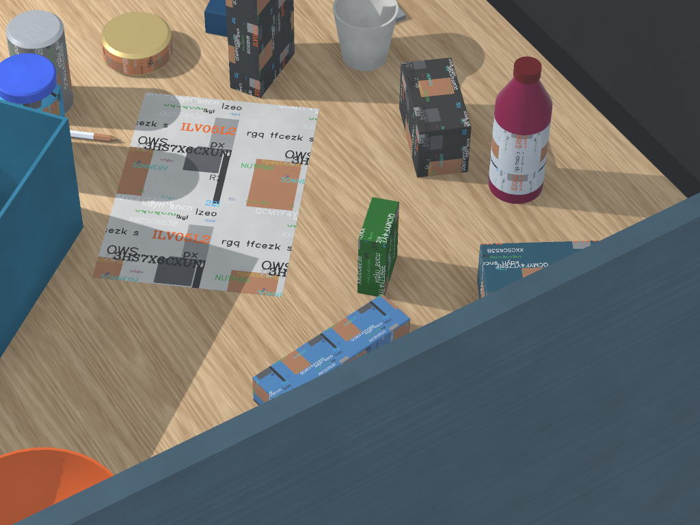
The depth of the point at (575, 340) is 148 centimeters.
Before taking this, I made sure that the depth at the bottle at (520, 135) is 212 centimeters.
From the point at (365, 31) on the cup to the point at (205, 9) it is 21 centimeters.
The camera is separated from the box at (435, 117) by 219 centimeters.
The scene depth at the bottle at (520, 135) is 212 centimeters.
